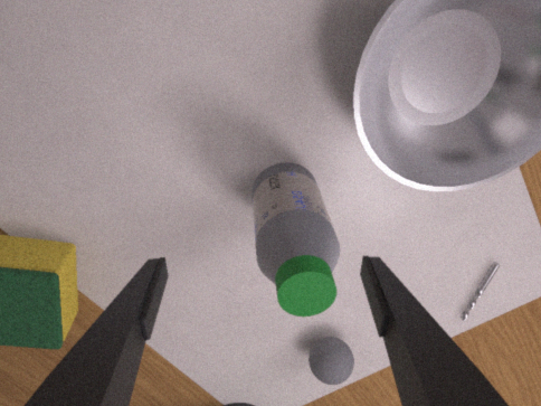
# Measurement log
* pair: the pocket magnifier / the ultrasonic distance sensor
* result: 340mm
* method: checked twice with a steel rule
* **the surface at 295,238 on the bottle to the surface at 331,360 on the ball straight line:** 177mm
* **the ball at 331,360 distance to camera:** 341mm
